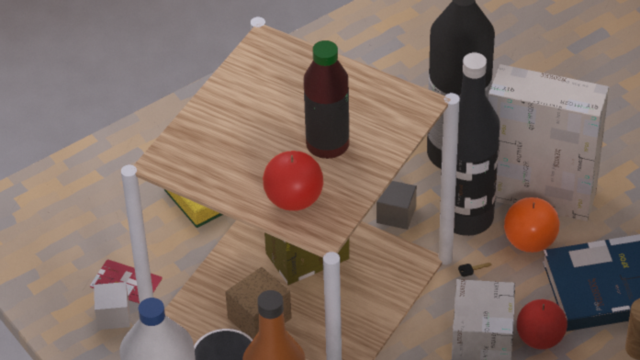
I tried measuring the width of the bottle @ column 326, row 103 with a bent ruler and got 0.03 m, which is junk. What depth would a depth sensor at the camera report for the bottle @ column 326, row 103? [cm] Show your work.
Actual size ≈ 5.3 cm
Edges: (304, 100), (348, 99)
Size in pixels = √((348 - 304)² + (100 - 99)²) = 44 px
Focal length ≈ 2050 px
Distance = focal length × actual size / size in pixels = 2050 × 5.3 / 44 = 246.9 cm
